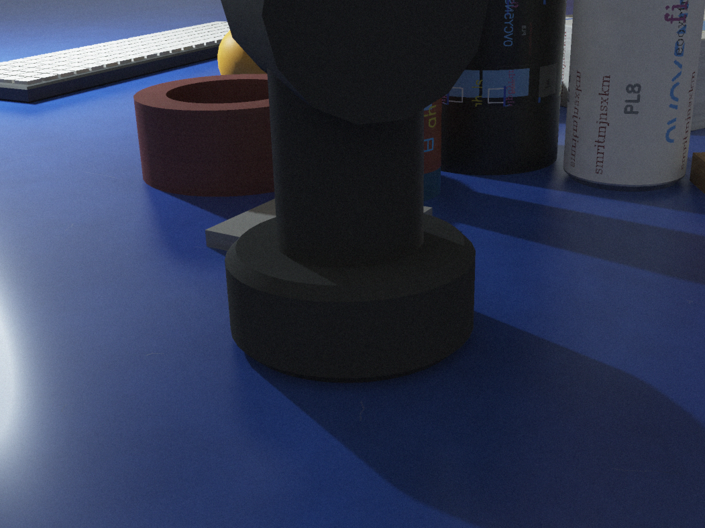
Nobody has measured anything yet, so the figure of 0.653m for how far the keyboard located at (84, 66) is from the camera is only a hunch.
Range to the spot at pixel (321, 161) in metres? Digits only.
0.282

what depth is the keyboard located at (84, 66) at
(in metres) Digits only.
0.83

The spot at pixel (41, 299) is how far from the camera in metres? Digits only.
0.365

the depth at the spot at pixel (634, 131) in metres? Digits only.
0.464

